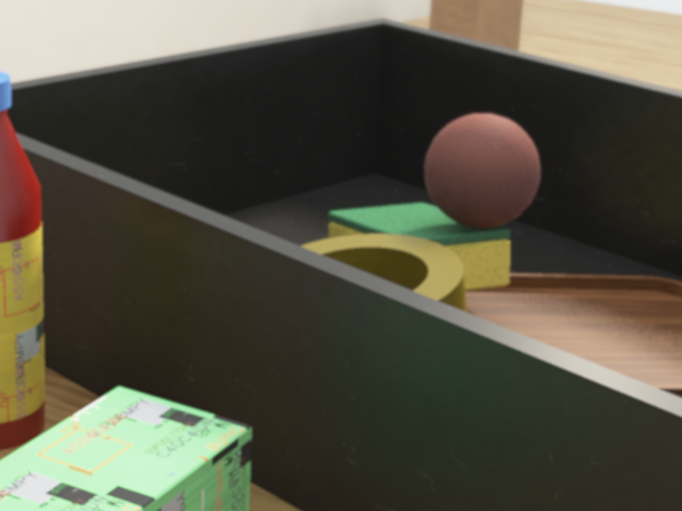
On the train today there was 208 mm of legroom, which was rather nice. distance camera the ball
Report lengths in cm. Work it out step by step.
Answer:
Actual span: about 6.5 cm
Edge pixels: (425, 171), (540, 171)
Span in the image = 540 - 425 = 115 px
Focal length: about 1510 px
Depth = focal length * actual span / span in the image = 1510 * 6.5 / 115 = 85.3 cm
